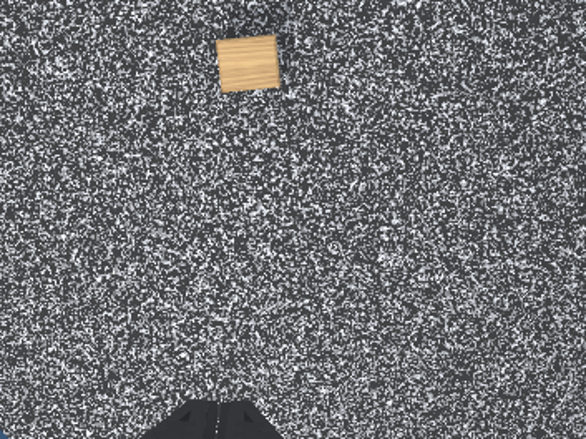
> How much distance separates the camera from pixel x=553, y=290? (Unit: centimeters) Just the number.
36.9
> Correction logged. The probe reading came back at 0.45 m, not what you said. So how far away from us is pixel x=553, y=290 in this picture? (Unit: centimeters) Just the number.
45
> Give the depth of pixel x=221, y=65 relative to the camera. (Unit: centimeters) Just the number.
37.1
